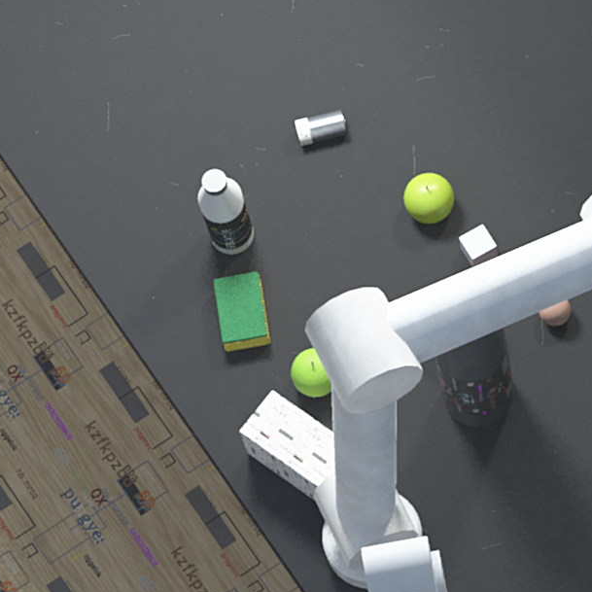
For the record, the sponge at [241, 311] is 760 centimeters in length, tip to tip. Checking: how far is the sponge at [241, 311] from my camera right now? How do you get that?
760 centimeters can't be right, so I'll go by the picture.
Real size ≈ 9.5 cm
Endpoints: (236, 275), (247, 347)
Apparent size = √((247 - 236)² + (347 - 275)²) = 73 px
Focal length ≈ 3260 px
Distance from the camera = focal length × real size / apparent size = 3260 × 9.5 / 73 = 424.2 cm
